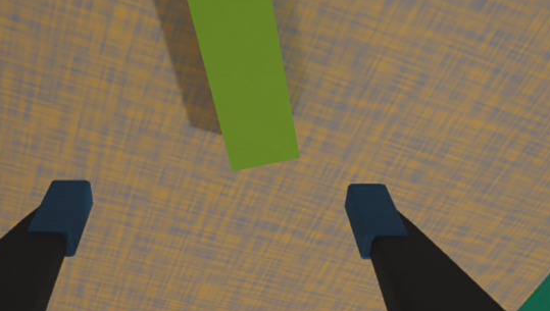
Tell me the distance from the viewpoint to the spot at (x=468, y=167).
around 302 mm

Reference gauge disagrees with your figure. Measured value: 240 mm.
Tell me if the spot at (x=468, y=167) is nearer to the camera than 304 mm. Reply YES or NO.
YES

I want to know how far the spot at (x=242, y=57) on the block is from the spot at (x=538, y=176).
around 158 mm

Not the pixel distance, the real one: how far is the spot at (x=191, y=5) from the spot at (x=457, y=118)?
around 128 mm

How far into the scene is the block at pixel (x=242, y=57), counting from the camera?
around 171 mm

